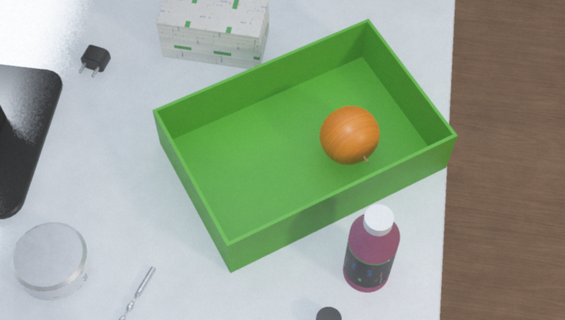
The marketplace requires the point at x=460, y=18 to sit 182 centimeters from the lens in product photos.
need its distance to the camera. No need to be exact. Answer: 207 centimeters
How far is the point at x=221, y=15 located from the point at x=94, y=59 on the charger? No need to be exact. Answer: 18 centimeters
